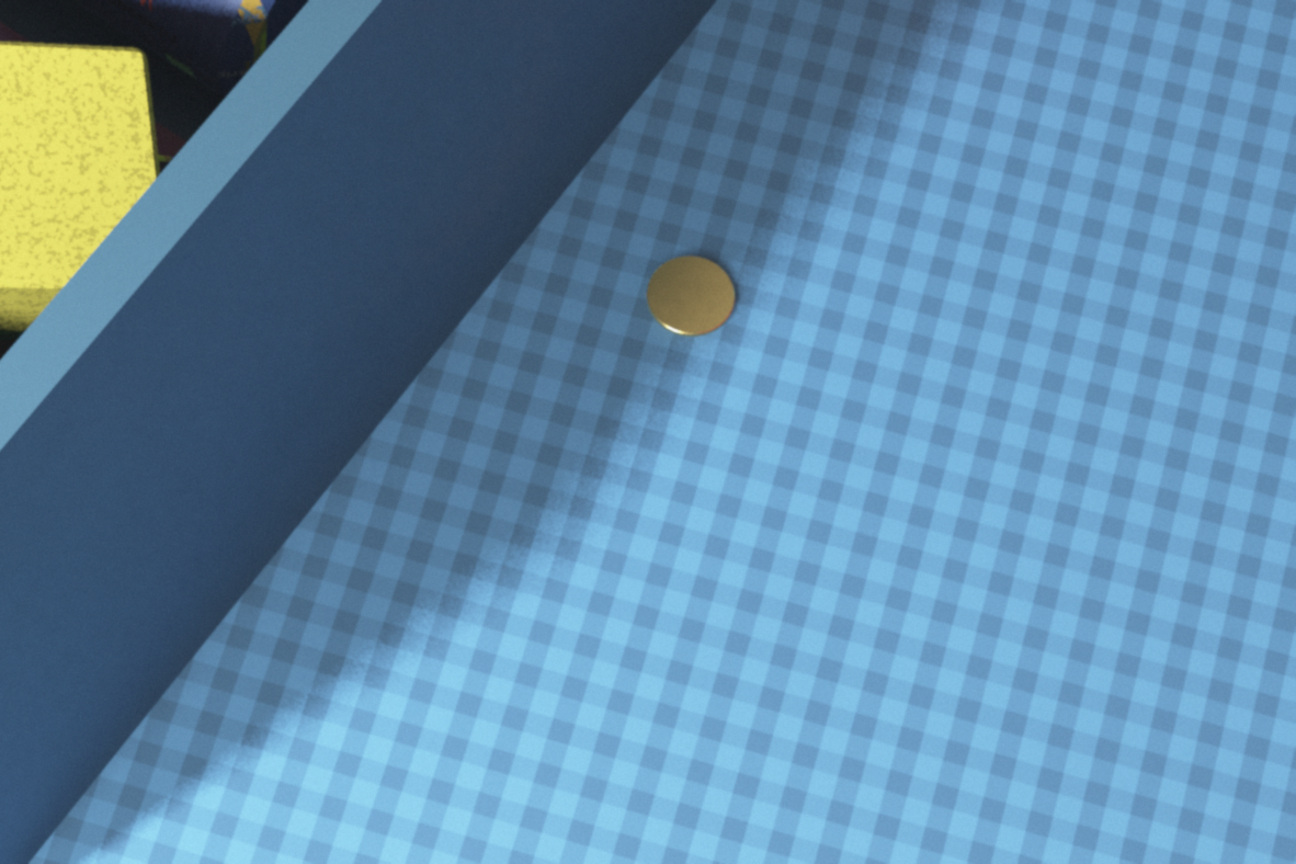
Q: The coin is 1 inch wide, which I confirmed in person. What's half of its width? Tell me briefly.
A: That would be 0.5 inches.
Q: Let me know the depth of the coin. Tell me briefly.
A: The scene depth at the coin is 41.6 inches.
